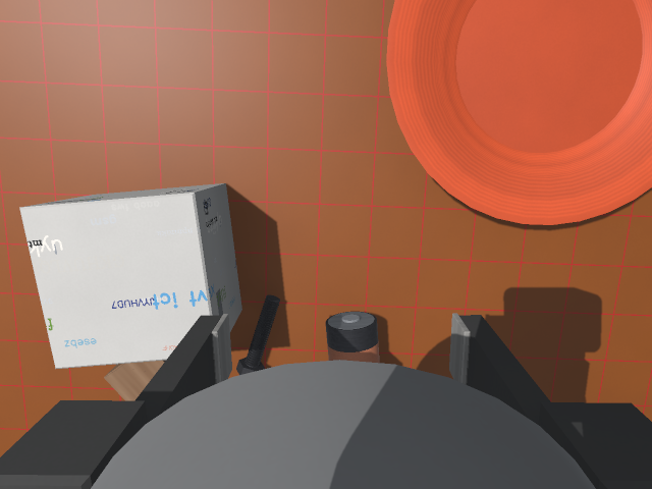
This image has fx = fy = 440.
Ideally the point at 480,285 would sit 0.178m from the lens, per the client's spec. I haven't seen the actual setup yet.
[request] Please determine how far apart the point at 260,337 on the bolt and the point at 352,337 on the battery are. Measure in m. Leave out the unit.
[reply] 0.05
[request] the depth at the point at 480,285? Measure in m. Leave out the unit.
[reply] 0.233
